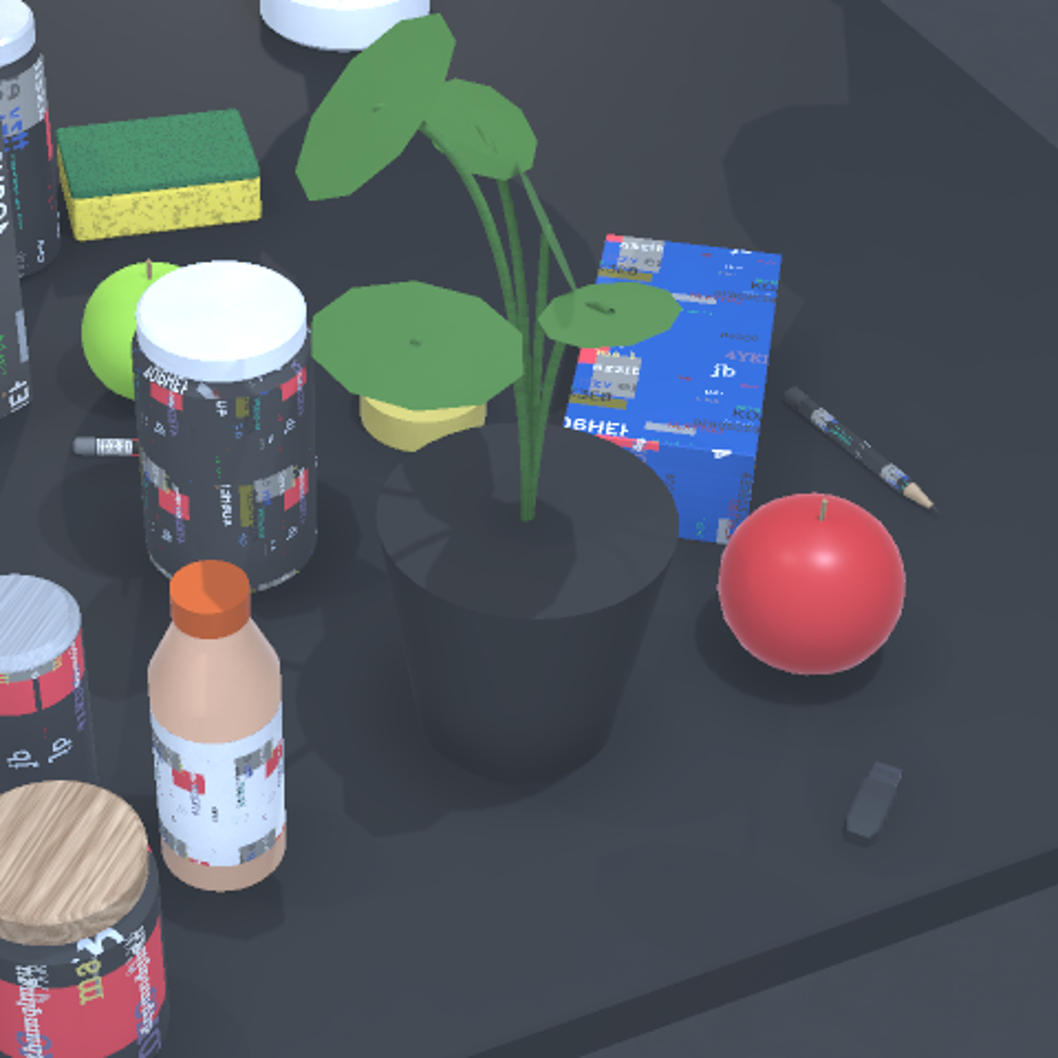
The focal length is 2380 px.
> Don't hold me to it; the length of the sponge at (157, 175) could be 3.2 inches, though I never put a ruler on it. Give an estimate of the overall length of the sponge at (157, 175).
4.2 inches
